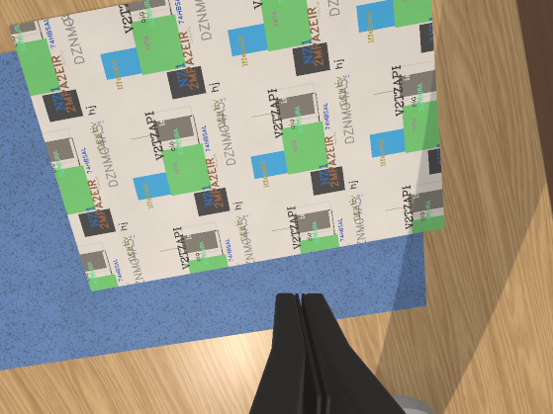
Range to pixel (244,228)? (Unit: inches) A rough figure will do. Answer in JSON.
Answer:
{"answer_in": 16}
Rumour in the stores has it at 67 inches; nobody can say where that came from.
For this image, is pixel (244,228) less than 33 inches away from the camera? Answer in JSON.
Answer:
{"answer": true}
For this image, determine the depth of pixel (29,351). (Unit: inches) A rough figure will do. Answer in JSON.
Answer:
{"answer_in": 17}
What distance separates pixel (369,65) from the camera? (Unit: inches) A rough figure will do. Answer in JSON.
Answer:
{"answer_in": 15}
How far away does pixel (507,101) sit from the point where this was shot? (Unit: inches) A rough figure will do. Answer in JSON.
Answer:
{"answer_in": 15}
